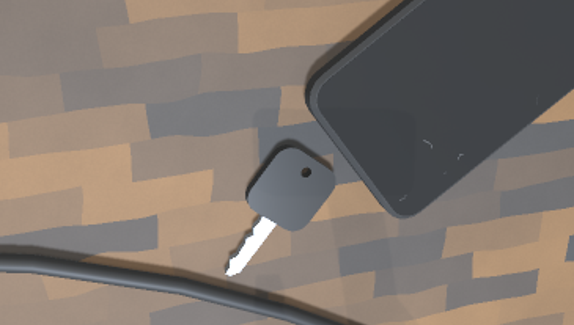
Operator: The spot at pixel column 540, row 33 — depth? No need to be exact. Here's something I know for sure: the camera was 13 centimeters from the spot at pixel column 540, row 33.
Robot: 13 centimeters.
